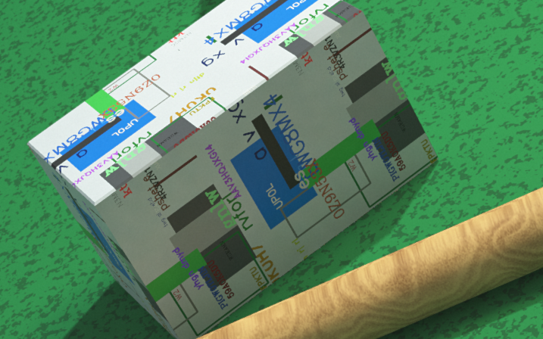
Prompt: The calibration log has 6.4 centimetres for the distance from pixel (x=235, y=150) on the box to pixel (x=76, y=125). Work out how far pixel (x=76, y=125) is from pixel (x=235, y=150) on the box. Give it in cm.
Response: The 3D distance between pixel (x=235, y=150) on the box and pixel (x=76, y=125) comes to 6.4 centimetres.

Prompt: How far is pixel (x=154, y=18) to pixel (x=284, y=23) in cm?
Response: The 3D distance between pixel (x=154, y=18) and pixel (x=284, y=23) comes to 20.9 centimetres.

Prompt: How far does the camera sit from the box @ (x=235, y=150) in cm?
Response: The range from the camera to the box @ (x=235, y=150) is 71.7 centimetres.

